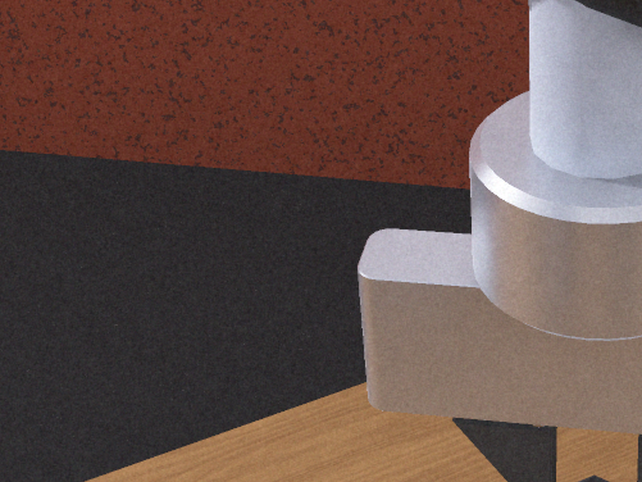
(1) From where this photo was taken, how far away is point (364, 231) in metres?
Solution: 2.585 m
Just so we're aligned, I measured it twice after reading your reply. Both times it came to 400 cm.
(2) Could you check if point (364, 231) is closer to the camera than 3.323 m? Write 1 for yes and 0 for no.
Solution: 0
